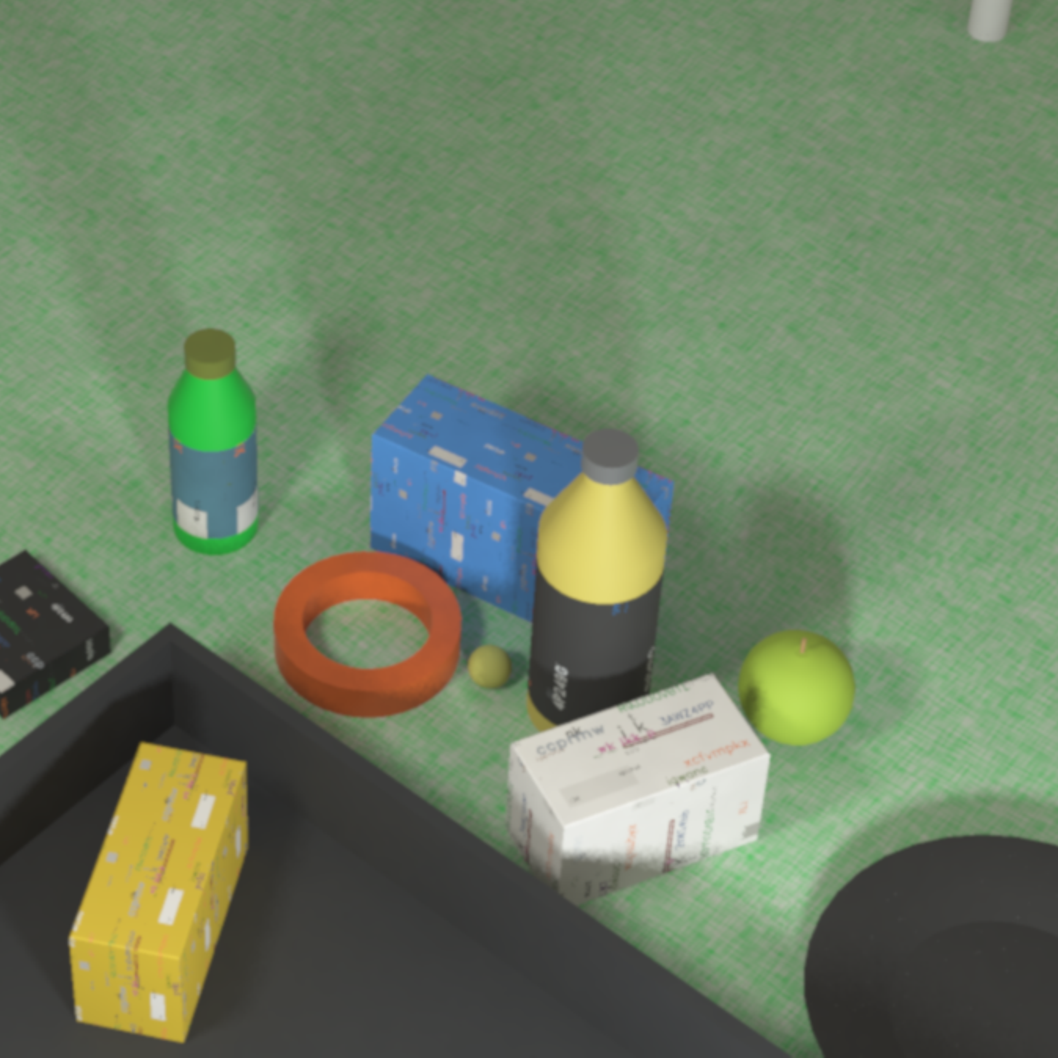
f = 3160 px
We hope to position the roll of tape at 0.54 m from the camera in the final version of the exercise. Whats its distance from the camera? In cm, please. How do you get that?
Actual span ≈ 10.7 cm
Endpoints: (273, 634), (459, 634)
Apparent span = 459 - 273 = 186 px
Distance = focal length * actual span / apparent span = 3160 * 10.7 / 186 = 181.8 cm
